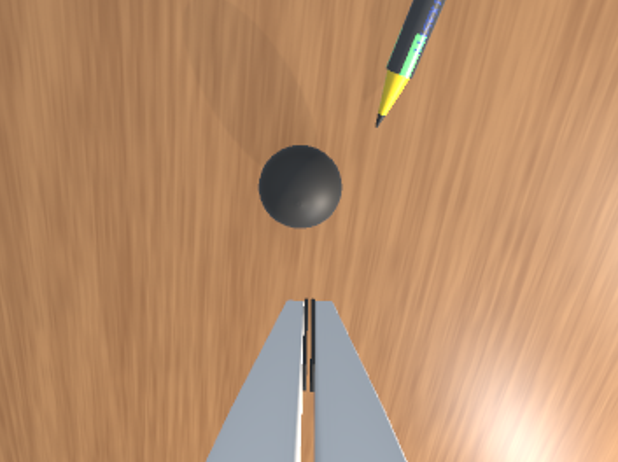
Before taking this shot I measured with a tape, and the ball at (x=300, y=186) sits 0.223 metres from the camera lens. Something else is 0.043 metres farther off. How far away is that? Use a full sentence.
That would be 0.266 metres.
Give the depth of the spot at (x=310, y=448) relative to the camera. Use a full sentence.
The scene depth at the spot at (x=310, y=448) is 0.347 metres.
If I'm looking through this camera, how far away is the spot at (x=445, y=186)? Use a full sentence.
The camera is separated from the spot at (x=445, y=186) by 0.262 metres.
